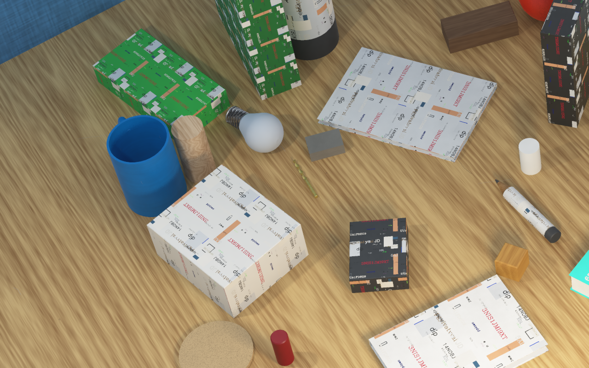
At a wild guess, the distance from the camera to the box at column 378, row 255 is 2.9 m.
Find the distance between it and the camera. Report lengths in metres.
2.28

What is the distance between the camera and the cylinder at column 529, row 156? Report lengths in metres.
2.33

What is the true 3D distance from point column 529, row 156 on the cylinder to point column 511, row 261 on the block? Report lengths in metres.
0.16

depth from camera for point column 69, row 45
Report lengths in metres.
2.63

